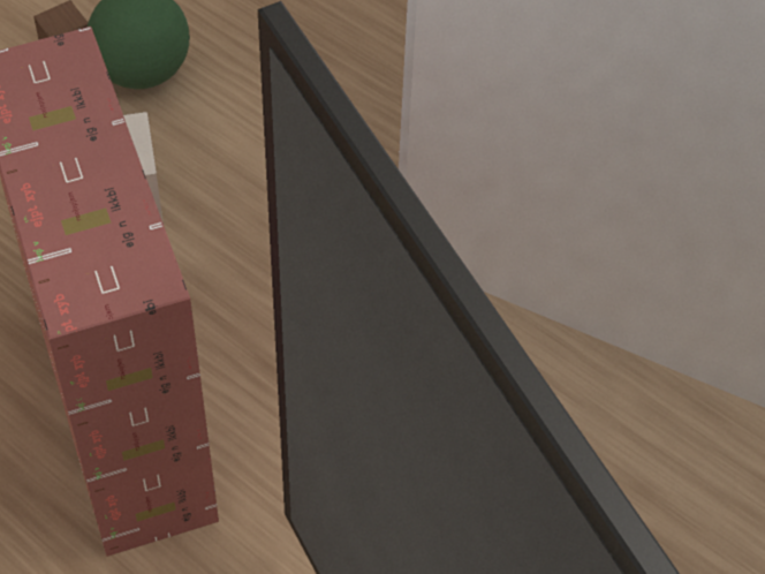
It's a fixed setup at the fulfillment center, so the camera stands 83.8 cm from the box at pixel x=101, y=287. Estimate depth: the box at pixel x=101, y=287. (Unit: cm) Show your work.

Distance from the camera = 83.8 cm (as stated)
So the depth is 83.8 cm.
